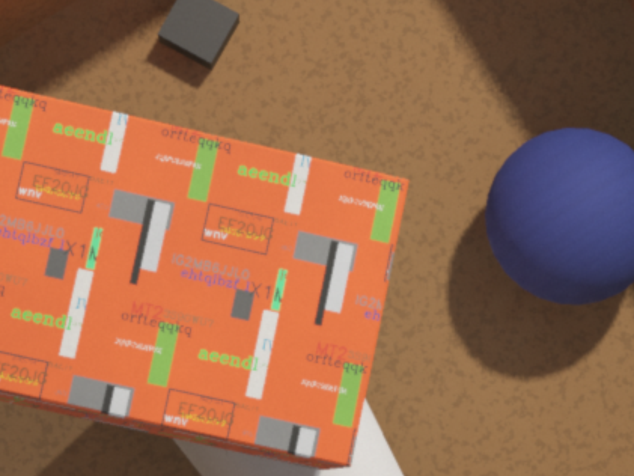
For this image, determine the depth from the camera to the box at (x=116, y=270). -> 76.6 cm
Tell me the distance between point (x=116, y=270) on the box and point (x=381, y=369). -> 17.4 cm
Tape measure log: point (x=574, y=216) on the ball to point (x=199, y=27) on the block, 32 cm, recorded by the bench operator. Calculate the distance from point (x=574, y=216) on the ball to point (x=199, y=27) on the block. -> 32 cm
